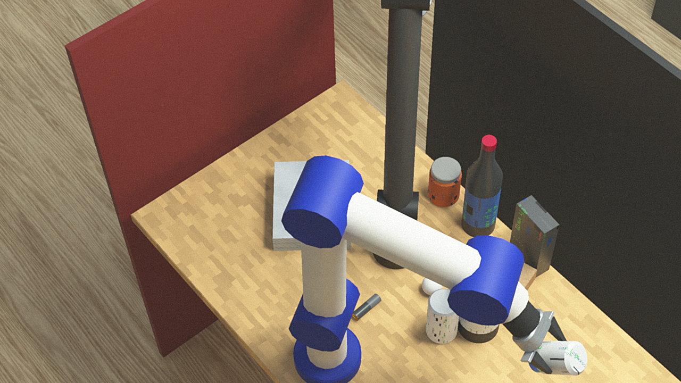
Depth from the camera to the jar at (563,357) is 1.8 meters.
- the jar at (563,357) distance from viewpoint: 1.8 meters.
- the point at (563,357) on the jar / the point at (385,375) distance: 0.4 meters.
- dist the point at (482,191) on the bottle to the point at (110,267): 1.2 meters.
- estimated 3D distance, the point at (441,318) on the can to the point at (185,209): 0.6 meters.
